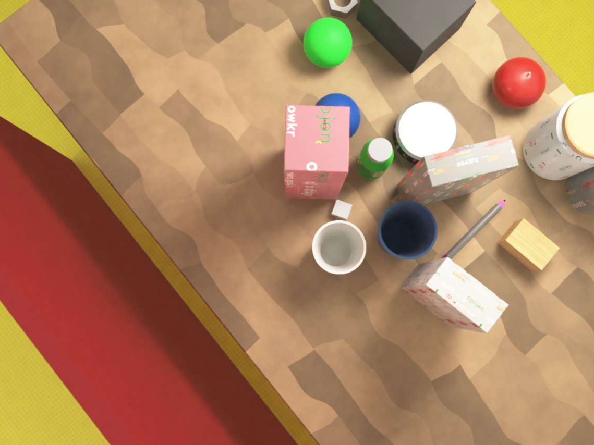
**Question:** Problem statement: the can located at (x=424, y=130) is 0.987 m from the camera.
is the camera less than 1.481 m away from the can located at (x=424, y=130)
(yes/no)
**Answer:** yes

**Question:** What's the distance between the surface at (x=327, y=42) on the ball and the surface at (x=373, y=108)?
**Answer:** 0.128 m

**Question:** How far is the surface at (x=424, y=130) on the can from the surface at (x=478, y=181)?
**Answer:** 0.153 m

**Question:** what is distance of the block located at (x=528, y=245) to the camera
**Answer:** 0.967 m

